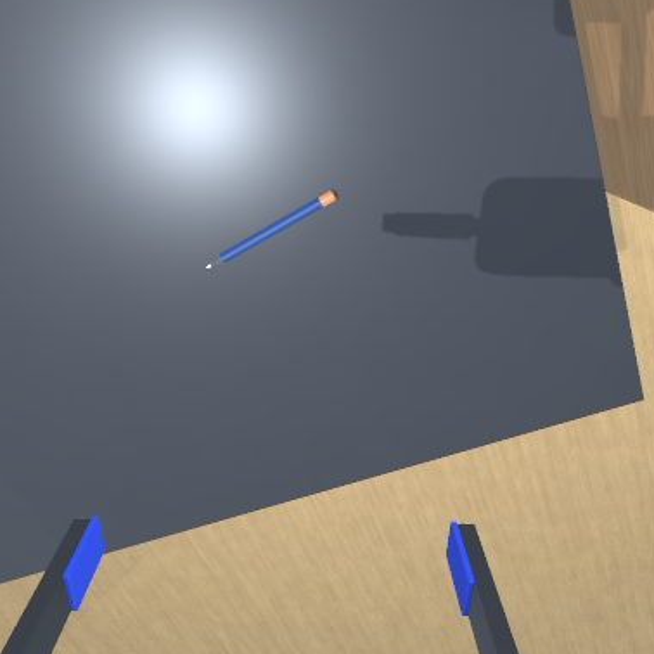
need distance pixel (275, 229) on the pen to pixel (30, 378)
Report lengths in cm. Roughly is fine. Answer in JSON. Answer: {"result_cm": 29}
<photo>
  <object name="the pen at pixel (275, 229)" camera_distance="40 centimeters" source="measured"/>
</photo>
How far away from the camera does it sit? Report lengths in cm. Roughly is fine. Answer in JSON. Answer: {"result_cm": 40}
